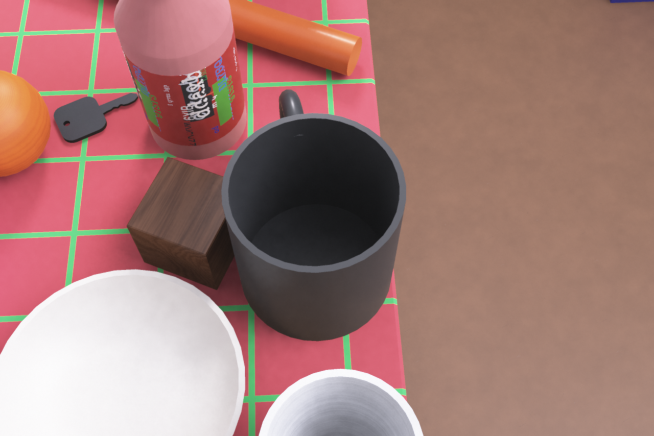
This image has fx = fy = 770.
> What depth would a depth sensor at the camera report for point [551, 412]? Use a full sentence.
The z-distance from the camera to point [551, 412] is 52.3 inches.
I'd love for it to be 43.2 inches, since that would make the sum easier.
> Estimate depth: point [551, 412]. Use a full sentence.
The camera depth at point [551, 412] is 52.3 inches.
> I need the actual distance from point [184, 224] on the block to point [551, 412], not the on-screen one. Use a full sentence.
The direct distance between point [184, 224] on the block and point [551, 412] works out to 43.2 inches.
